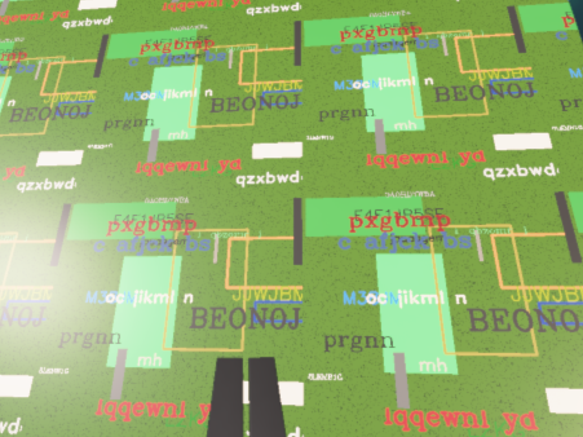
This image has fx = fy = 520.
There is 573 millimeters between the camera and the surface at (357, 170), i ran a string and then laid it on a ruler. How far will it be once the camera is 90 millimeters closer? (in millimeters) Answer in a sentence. Going by the figure you gave, it's 483 millimeters.
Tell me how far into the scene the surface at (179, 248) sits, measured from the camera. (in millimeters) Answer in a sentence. The depth is 543 millimeters.
